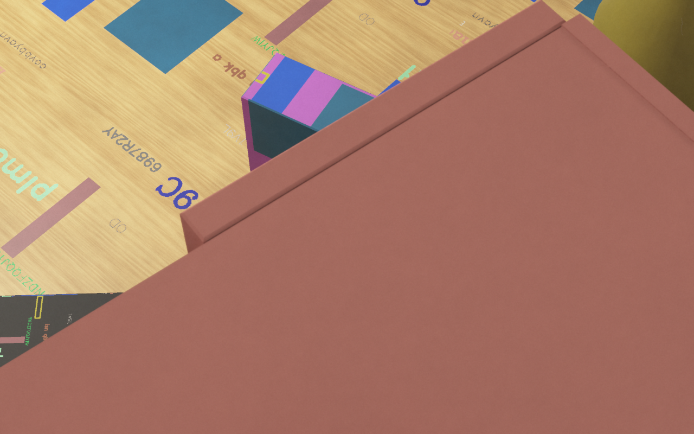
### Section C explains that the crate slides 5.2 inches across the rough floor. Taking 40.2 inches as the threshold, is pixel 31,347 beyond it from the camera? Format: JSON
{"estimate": false}

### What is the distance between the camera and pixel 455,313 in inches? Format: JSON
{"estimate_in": 15.5}

